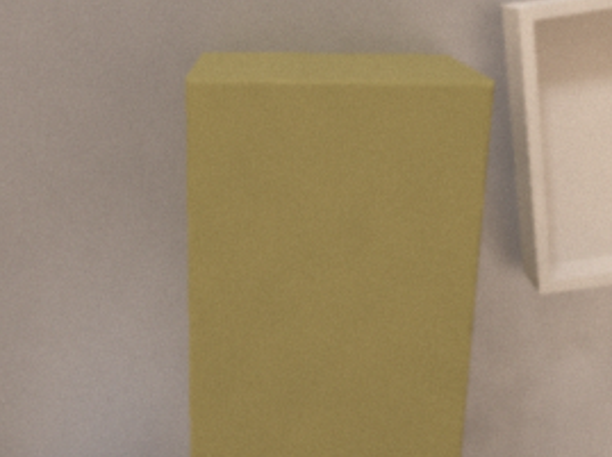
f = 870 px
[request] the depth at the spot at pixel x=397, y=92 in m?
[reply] 0.164
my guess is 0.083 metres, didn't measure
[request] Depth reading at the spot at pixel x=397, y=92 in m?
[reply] 0.164
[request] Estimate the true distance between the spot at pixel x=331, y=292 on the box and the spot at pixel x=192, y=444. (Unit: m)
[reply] 0.045
